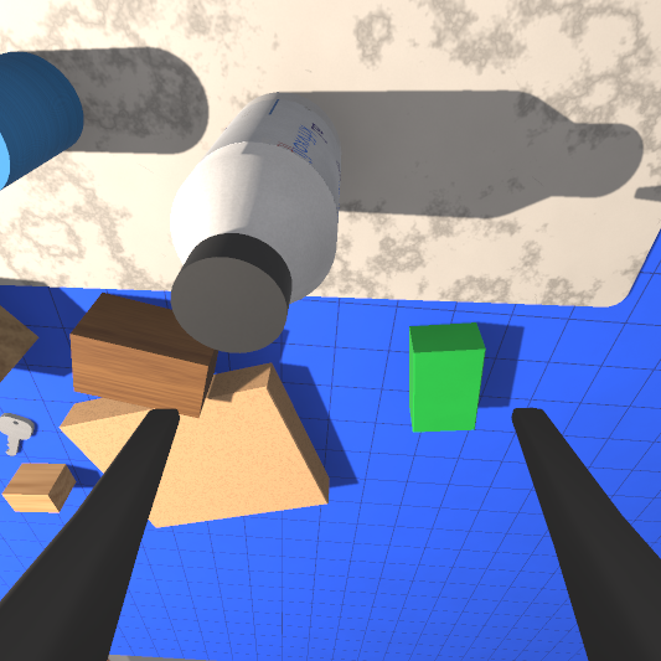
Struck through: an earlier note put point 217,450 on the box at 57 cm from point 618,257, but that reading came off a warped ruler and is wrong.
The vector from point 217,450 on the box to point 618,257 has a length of 28 cm.
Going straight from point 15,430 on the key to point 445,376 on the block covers 32 cm.
